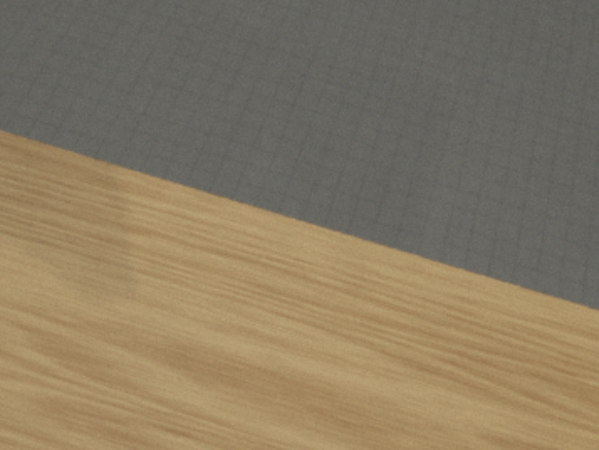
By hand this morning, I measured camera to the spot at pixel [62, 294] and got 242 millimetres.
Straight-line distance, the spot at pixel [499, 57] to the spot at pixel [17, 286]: 1355 millimetres.
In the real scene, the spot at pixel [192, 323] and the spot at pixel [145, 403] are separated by 29 millimetres, point to point.
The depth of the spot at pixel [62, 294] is 242 millimetres.
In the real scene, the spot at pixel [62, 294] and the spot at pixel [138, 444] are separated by 53 millimetres, point to point.
